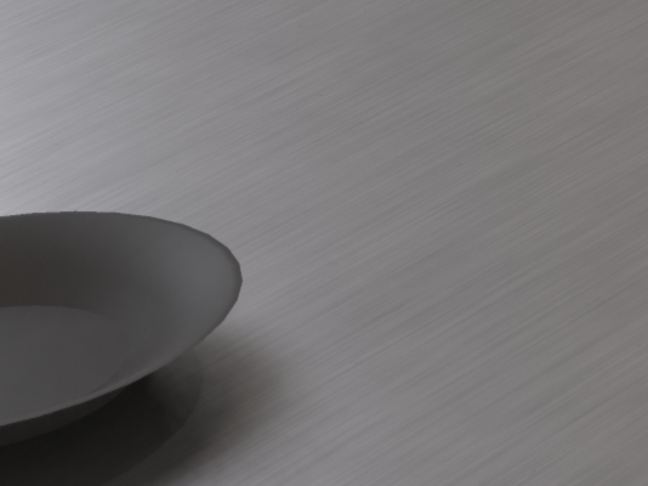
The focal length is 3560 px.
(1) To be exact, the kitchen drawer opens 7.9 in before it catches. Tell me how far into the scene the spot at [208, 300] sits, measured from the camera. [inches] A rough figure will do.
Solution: 40
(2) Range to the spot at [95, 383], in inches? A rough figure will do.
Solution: 39
